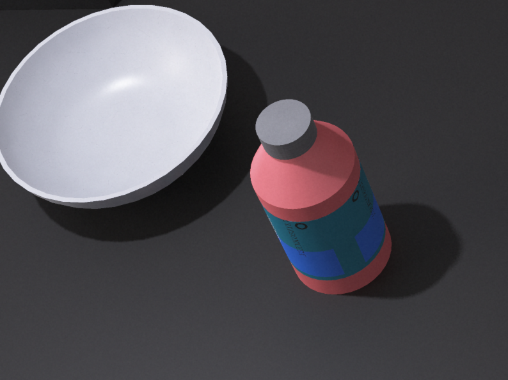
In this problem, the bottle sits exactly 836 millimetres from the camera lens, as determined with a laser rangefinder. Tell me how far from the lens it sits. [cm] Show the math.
Depth = 83.6 cm (given)
Answer: 83.6 cm
